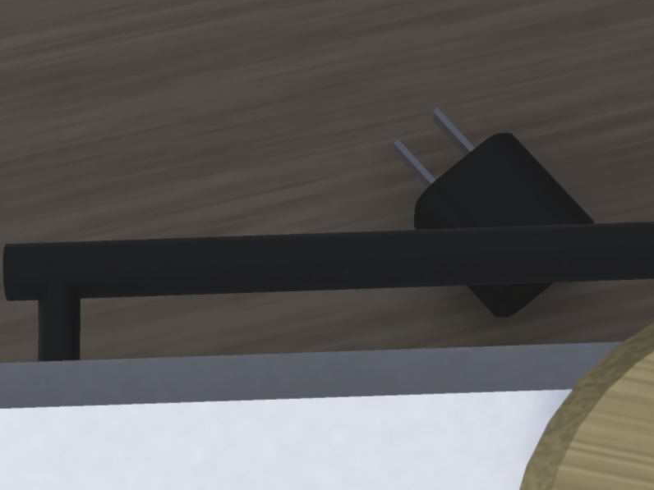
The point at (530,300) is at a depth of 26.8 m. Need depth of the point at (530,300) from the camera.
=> 26.8 m can't be right. It looks like about 26.8 in.
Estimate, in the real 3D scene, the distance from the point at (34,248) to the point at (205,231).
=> 6.6 in
